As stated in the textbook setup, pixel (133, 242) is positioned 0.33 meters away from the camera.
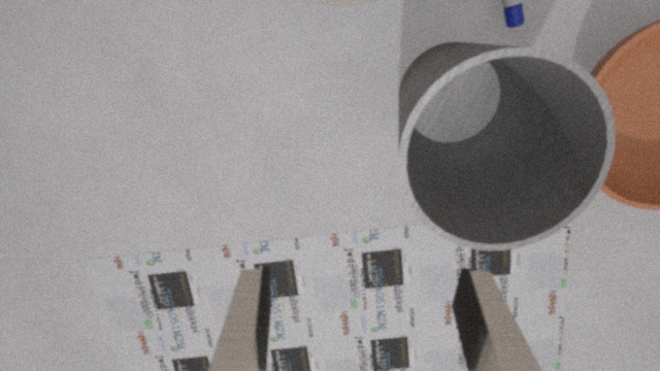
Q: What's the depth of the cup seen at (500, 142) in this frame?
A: 0.279 meters.
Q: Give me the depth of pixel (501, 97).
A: 0.29 meters.
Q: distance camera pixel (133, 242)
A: 0.33 meters.
